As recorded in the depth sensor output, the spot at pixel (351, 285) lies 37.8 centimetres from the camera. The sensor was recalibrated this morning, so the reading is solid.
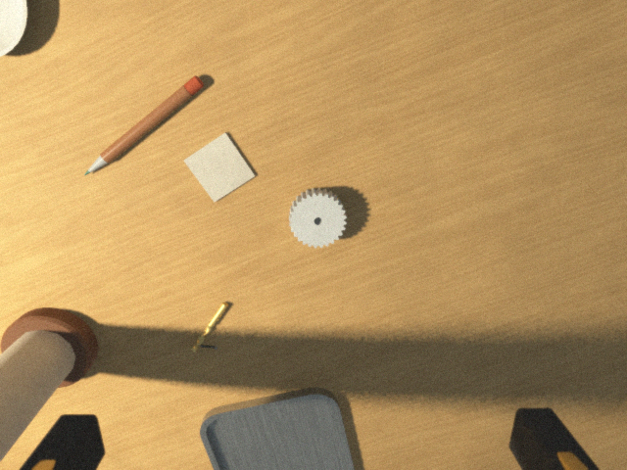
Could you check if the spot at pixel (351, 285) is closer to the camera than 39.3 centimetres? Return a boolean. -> true
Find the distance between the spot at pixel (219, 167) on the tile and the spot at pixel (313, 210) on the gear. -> roughly 8.6 centimetres
